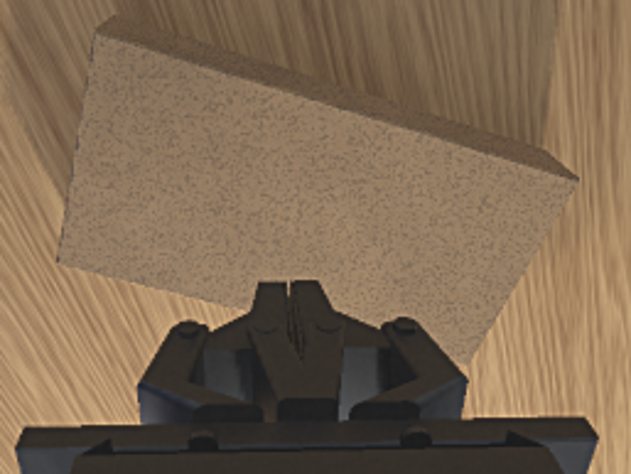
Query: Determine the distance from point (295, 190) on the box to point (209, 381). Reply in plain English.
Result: Straight line: 8.3 cm.
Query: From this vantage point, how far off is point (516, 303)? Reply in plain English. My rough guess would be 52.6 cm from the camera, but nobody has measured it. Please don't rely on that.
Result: I'd estimate 25.2 cm.
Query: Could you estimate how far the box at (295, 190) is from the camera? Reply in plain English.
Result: I'd estimate 19 cm.
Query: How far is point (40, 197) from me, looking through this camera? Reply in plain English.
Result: The depth is 21.3 cm.
